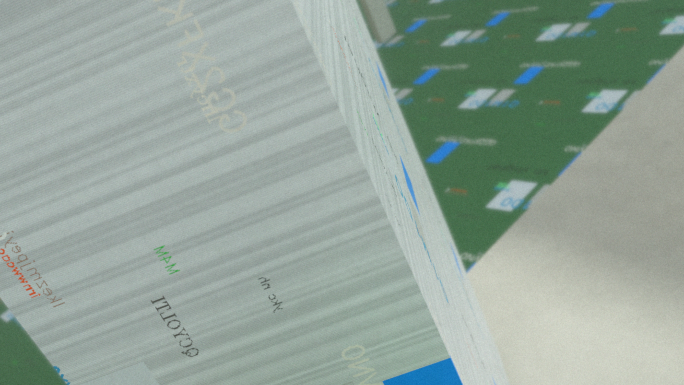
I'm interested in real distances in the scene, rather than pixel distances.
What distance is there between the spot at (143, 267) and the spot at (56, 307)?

1.5cm

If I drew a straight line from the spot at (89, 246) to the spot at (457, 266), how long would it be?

18.3cm

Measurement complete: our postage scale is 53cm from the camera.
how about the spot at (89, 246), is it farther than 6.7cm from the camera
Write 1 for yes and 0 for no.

1

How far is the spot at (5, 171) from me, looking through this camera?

10.1cm

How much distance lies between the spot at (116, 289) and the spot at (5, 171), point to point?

2.3cm

